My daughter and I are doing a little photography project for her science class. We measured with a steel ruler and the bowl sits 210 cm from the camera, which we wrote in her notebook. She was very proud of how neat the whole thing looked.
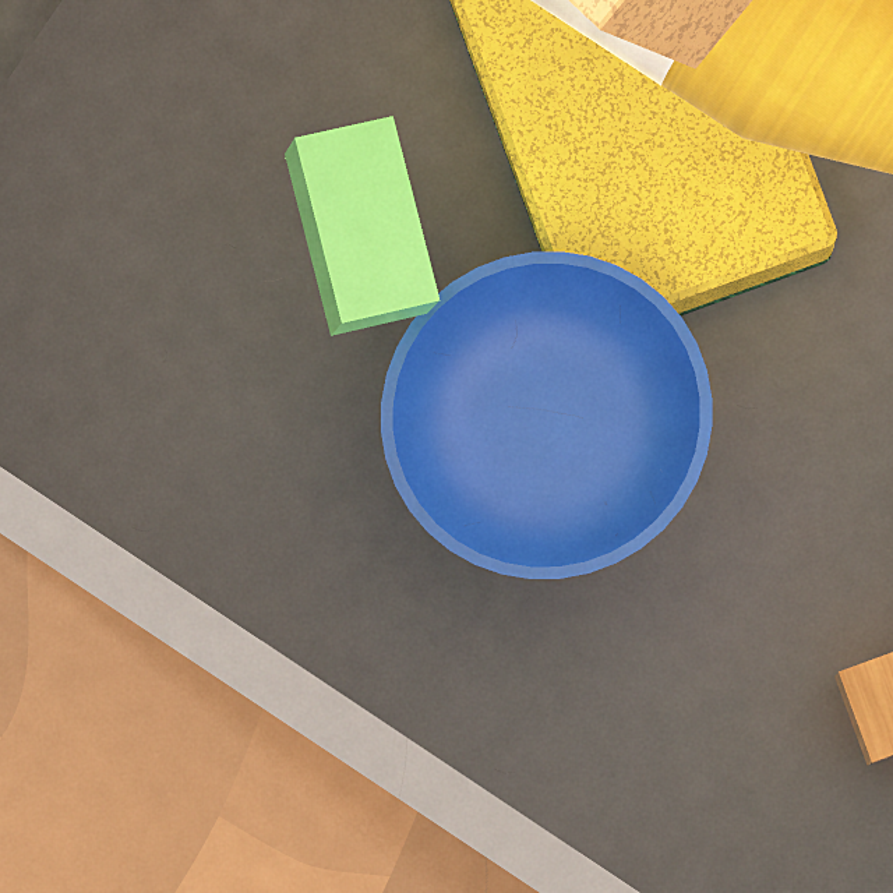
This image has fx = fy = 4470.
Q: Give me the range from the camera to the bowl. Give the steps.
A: Depth ≈ 210.0 cm (as stated)
Answer: 210.0 cm
